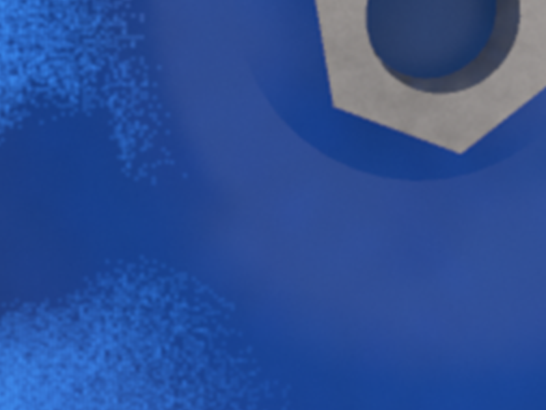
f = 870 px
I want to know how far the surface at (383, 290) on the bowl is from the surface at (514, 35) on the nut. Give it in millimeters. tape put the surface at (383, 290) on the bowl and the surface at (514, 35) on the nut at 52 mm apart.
A straight line from the surface at (383, 290) on the bowl to the surface at (514, 35) on the nut would be 52 mm long.
